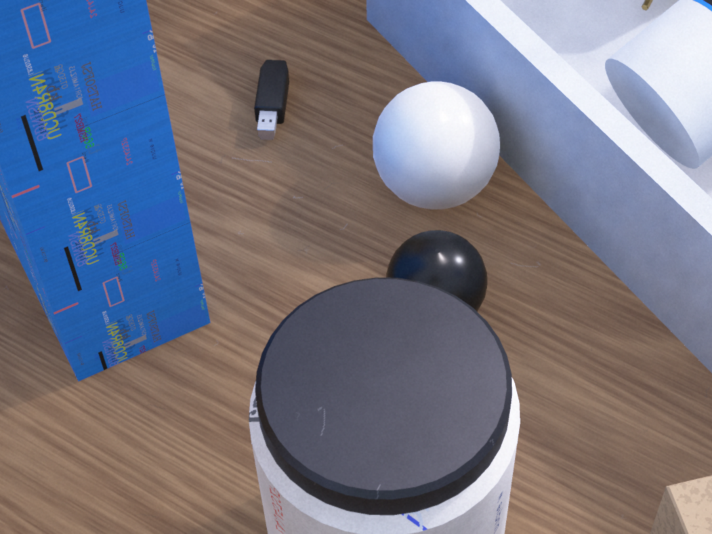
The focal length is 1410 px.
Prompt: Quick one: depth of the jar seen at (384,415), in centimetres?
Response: 43.9

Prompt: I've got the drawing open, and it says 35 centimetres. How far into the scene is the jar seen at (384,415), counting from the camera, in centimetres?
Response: 35

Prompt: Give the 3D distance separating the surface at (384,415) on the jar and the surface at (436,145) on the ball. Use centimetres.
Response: 15.2

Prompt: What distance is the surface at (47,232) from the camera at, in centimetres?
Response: 41.1

